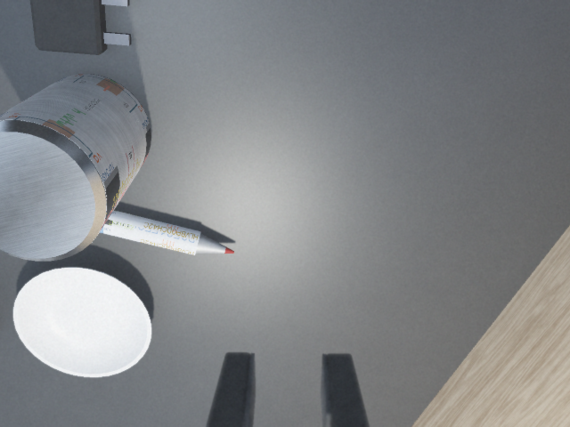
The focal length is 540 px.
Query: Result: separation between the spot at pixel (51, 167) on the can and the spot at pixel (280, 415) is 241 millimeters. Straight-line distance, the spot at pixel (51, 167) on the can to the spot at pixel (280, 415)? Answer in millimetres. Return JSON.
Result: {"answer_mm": 241}
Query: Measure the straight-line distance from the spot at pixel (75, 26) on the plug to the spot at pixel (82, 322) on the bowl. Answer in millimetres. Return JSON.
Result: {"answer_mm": 172}
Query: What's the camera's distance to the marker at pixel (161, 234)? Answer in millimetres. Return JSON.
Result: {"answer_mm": 284}
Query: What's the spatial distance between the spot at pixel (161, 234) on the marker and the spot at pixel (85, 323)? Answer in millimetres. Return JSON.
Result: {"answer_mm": 85}
